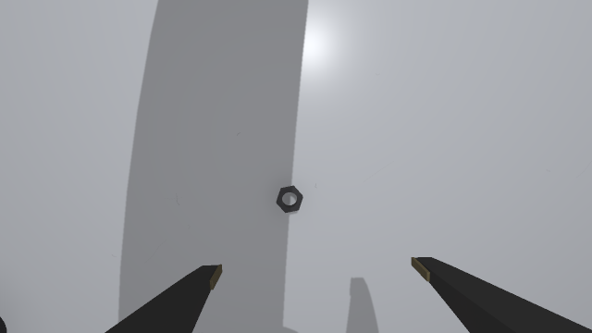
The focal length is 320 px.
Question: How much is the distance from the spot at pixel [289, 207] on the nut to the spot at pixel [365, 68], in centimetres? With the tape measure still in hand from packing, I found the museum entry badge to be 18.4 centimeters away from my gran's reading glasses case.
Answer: Around 12.8 centimeters

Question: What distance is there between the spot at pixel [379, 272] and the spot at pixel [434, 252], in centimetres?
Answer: Around 5 centimeters

